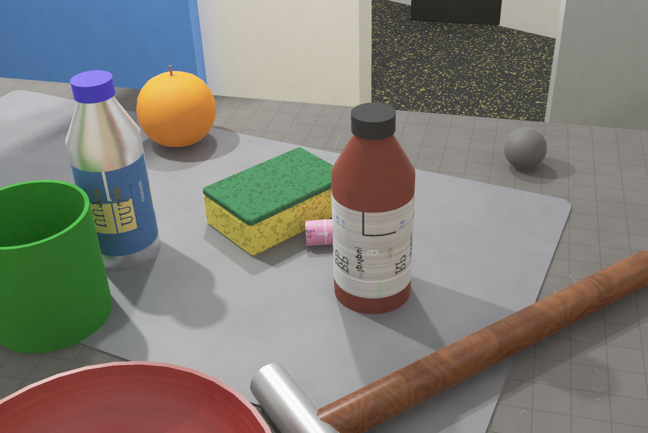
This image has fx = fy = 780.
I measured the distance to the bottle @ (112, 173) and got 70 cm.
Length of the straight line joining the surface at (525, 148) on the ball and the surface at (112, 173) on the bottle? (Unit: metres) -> Approximately 0.448 m
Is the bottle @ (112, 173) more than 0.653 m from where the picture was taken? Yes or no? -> Yes
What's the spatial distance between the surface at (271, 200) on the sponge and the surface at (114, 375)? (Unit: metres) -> Approximately 0.266 m
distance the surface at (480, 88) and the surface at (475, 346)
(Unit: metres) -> Approximately 2.649 m
